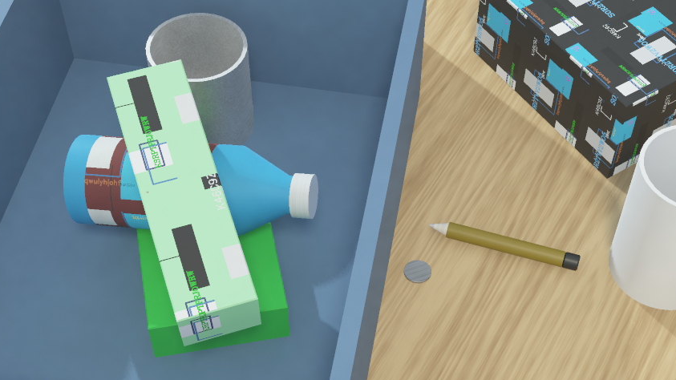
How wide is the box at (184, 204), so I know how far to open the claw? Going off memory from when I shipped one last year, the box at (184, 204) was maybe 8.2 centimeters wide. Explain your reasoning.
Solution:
Distance ≈ 69.6 cm
Opposite edges: (145, 211), (222, 189)
Size in pixels = √((222 − 145)² + (211 − 189)²) = 80 px
Focal length ≈ 1140 px
True size = distance × size in pixels / focal length = 69.6 × 80 / 1140 = 4.9 cm
